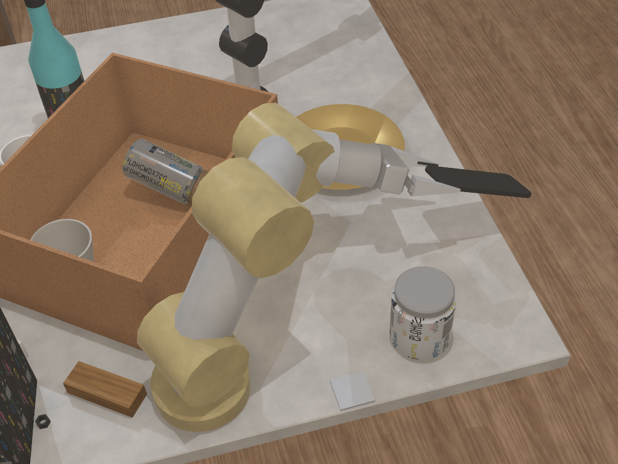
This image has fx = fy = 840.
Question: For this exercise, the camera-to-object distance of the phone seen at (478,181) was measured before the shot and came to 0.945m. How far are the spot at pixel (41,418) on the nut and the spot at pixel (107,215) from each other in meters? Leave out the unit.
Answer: 0.28

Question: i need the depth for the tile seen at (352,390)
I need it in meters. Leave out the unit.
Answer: 0.855

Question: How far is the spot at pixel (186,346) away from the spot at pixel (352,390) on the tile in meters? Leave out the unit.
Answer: 0.186

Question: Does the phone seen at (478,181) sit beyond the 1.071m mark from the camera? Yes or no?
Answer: No

